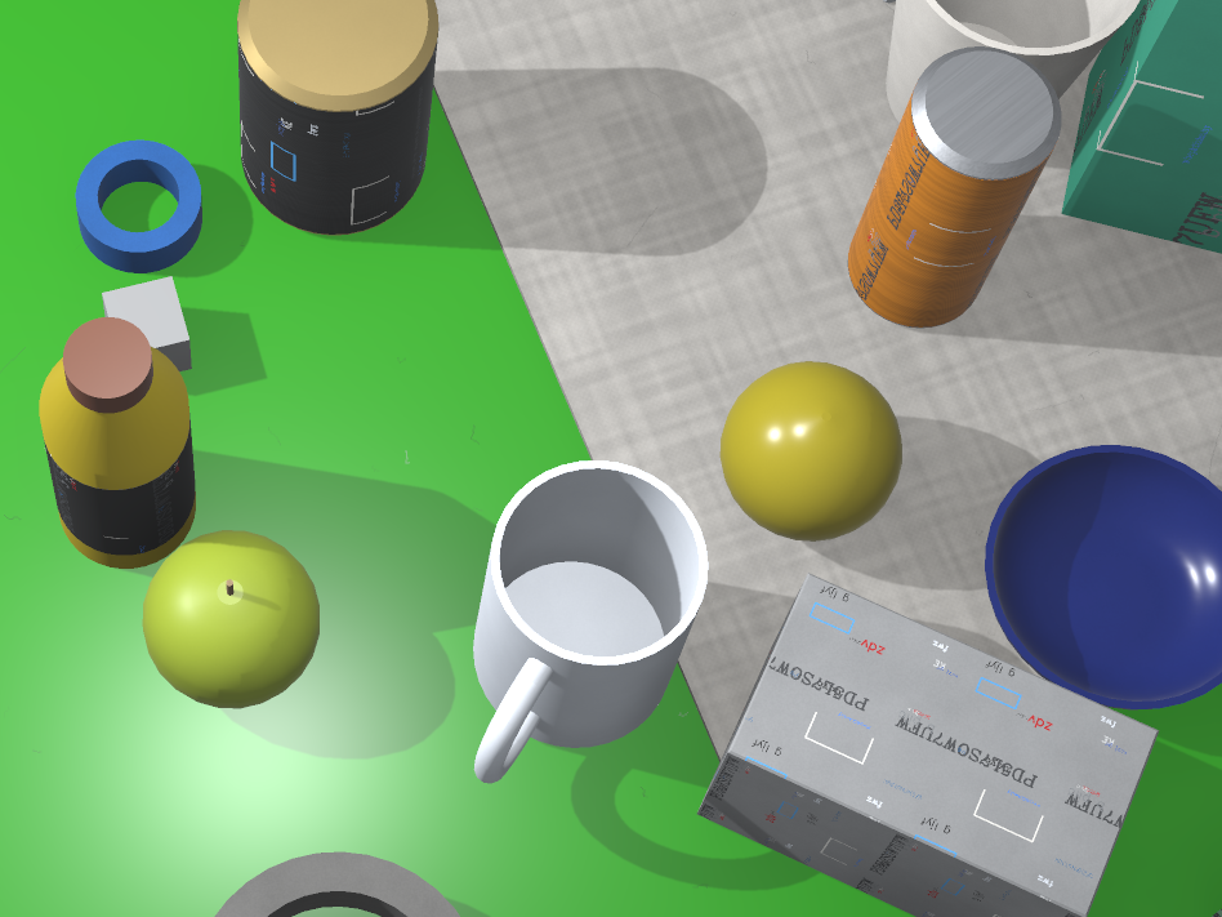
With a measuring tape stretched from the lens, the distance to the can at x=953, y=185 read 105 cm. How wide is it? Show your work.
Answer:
Depth ≈ 105.0 cm (given)
Edges: (886, 159), (1019, 216)
Size in pixels = √((1019 - 886)² + (216 - 159)²) = 145 px
Focal length ≈ 2910 px
Physical size = depth · size in pixels / focal length = 105.0 · 145 / 2910 = 5.2 cm
